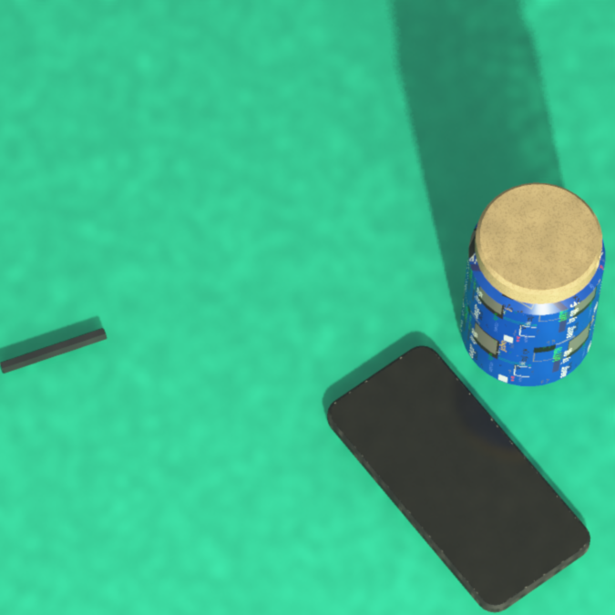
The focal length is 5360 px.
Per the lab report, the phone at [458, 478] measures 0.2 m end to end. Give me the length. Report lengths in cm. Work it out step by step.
Actual size ≈ 20.0 cm (as stated)
There's nothing to calculate: the length is 20.0 cm.
